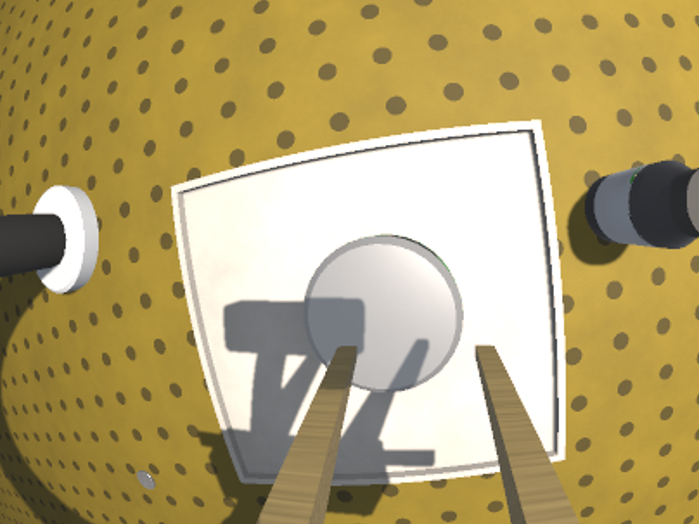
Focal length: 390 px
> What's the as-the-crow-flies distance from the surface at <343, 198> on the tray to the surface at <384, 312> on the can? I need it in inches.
3 inches
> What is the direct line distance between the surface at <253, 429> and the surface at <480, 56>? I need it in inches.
11.6 inches
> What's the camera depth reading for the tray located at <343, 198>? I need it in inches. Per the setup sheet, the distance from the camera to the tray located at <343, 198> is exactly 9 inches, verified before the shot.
9 inches
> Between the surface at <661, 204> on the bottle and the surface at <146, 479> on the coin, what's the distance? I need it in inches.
17.2 inches
